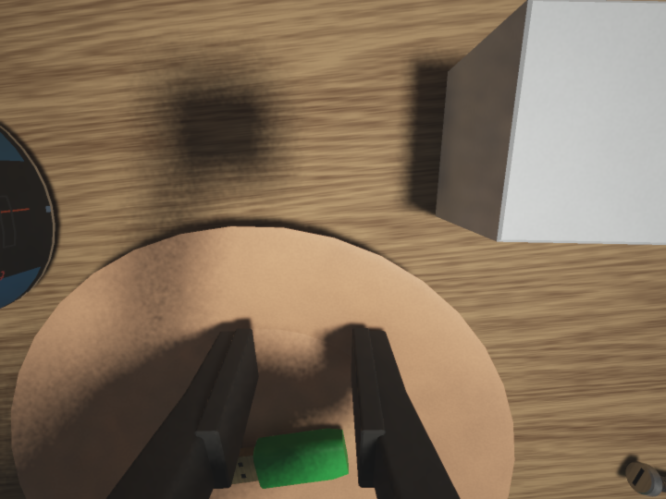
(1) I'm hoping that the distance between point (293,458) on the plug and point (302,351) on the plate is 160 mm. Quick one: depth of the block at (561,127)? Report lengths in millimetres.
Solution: 66 mm
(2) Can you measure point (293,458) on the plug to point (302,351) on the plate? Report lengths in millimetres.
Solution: 39 mm
